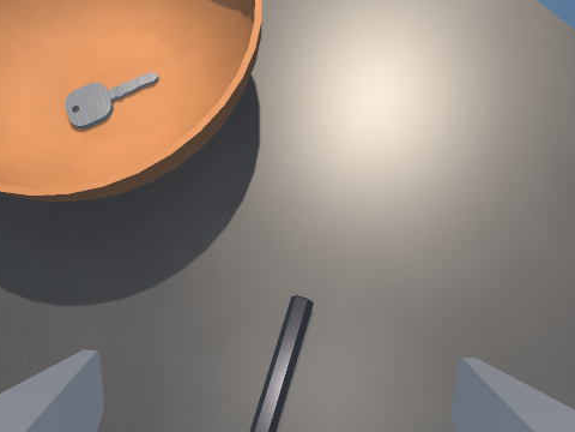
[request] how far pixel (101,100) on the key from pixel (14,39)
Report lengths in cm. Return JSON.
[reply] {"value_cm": 6.1}
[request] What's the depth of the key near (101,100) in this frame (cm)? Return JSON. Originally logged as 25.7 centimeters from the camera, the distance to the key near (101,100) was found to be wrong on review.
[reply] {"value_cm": 25.8}
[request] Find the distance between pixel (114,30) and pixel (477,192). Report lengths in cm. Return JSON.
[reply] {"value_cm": 20.5}
